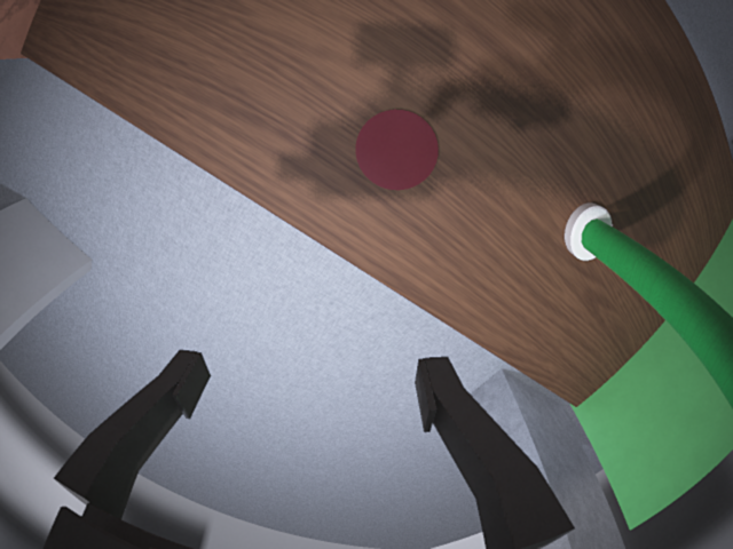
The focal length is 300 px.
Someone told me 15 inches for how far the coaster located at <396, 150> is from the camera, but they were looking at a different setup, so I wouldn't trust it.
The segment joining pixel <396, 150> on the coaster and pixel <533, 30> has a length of 10.2 inches.
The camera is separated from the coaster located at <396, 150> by 13.3 inches.
